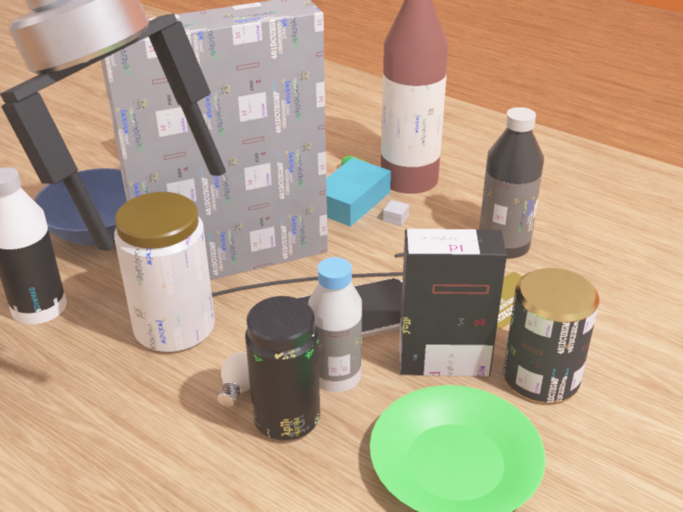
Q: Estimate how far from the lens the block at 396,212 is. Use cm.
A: 103.8 centimeters.
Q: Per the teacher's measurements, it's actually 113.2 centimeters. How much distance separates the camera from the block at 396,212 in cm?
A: 113.2 centimeters.
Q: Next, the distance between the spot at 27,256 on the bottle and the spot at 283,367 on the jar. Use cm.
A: 34 centimeters.
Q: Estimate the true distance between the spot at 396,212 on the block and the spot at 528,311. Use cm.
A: 34 centimeters.
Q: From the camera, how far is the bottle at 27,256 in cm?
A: 93.5 centimeters.
